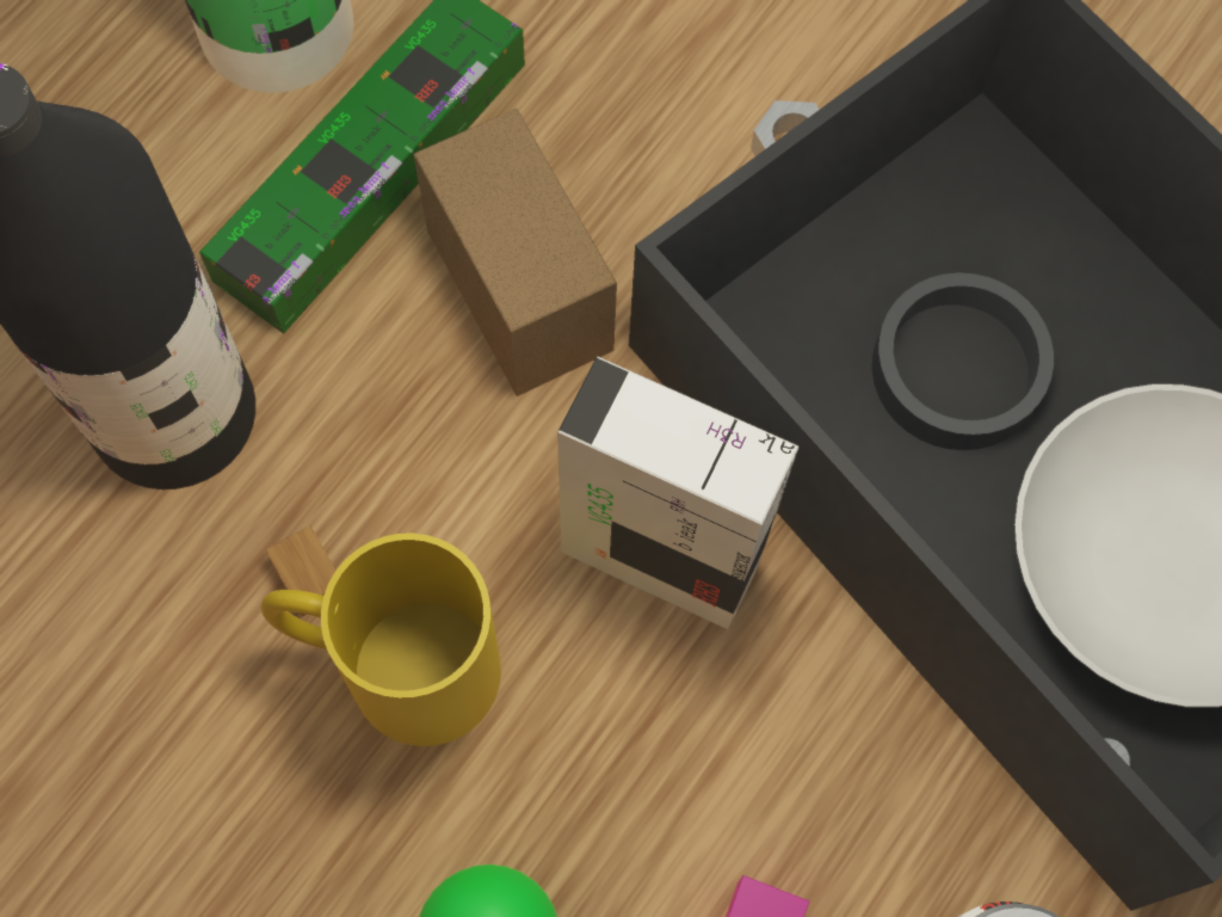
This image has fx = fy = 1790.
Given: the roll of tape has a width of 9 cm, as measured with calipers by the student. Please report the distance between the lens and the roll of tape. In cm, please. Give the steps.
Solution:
Physical size = 9.0 cm, as given
Edges: (880, 329), (1043, 394)
Apparent size = √((1043 - 880)² + (394 - 329)²) = 175 px
Distance = focal length · physical size / apparent size = 1790 · 9.0 / 175 = 92.1 cm
